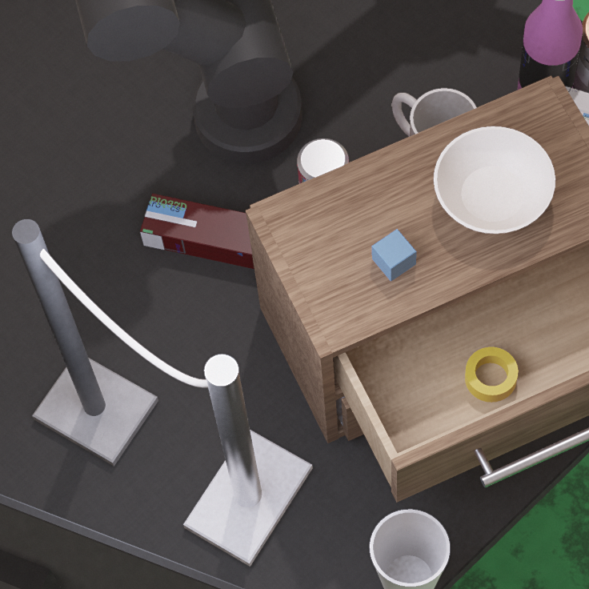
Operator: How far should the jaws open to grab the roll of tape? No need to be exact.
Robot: 5 cm
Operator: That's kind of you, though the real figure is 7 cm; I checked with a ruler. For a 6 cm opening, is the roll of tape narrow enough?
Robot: No
